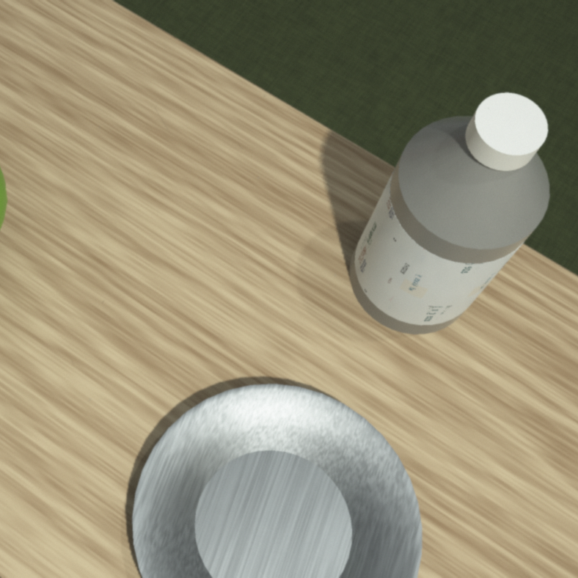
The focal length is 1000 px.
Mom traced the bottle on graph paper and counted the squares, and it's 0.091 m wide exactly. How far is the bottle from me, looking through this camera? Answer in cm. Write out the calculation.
Physical size ≈ 9.1 cm (your figure)
Edges: (397, 162), (509, 258)
Size in the image = √((509 − 397)² + (258 − 162)²) = 148 px
Distance = focal length × physical size / size in the image = 1000 × 9.1 / 148 = 61.5 cm
